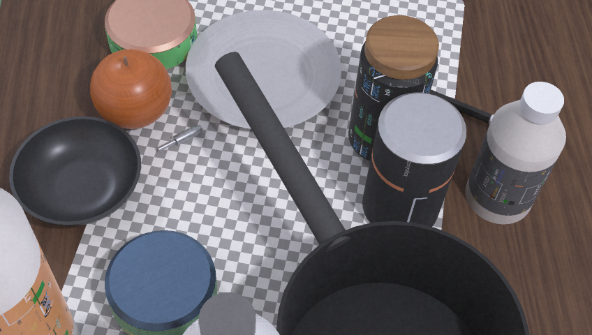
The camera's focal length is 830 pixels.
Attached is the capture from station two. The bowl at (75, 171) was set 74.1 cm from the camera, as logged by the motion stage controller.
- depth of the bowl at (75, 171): 74.1 cm
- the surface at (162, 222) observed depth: 72.1 cm
